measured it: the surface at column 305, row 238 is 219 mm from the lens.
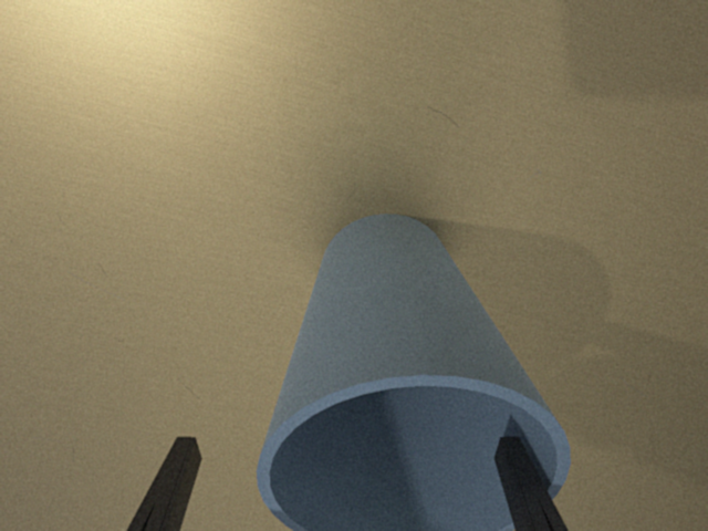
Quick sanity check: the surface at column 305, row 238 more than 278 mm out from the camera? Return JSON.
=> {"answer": false}
